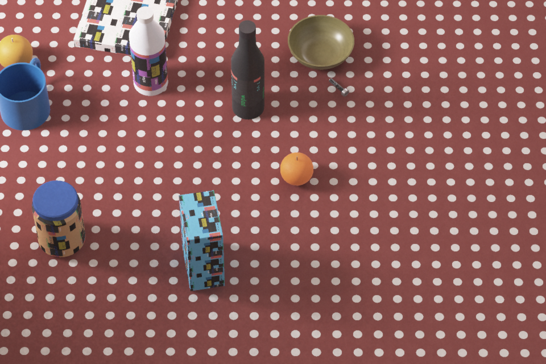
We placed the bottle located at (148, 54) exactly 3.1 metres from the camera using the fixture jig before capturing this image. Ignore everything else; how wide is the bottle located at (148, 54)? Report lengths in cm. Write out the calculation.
Distance from the camera ≈ 310.0 cm (from the question)
Endpoints: (131, 52), (165, 49)
Apparent span = sqrt((165 - 131)^2 + (52 - 49)^2) = 34 px
Focal length ≈ 1760 px
True span = distance from the camera * apparent span / focal length = 310.0 * 34 / 1760 = 6.0 cm
